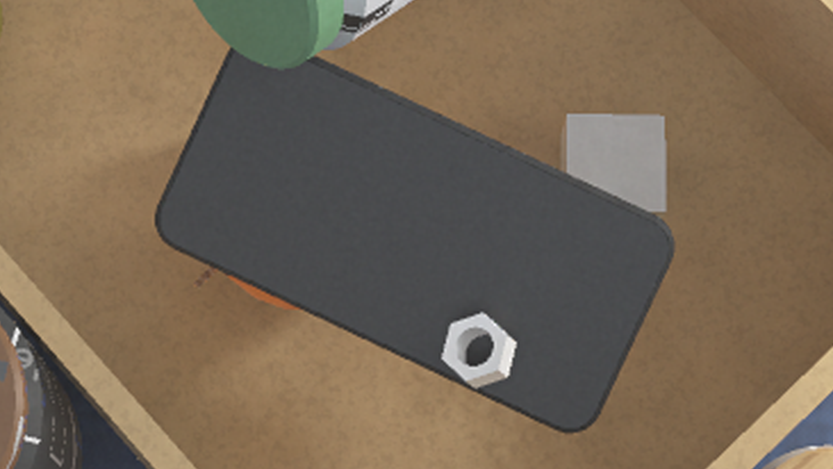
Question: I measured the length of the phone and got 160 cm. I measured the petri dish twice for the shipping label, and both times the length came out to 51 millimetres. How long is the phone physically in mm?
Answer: I think there's been a mix-up: it looks like 155 millimetres, not 160 cm.

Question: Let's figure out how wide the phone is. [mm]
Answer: Just about 75 millimetres.

